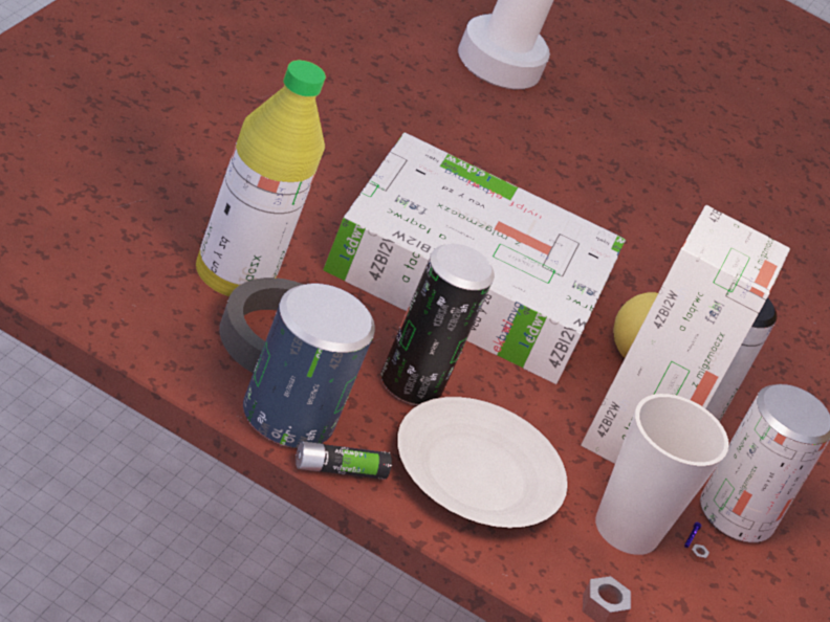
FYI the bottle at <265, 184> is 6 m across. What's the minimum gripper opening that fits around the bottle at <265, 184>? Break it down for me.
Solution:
6 m can't be right, so I'll go by the picture.
Distance ~ 167.0 cm
Edge pixels: (230, 164), (307, 193)
Apparent span = sqrt((307 - 230)**2 + (193 - 164)**2) = 82 px
Focal length ~ 2110 px
Real span = distance * apparent span / focal length = 167.0 * 82 / 2110 = 6.5 cm
